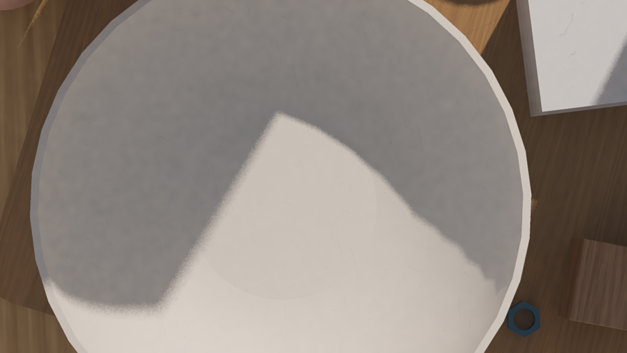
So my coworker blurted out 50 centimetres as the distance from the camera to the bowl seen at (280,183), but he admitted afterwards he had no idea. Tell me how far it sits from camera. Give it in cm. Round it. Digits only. 71
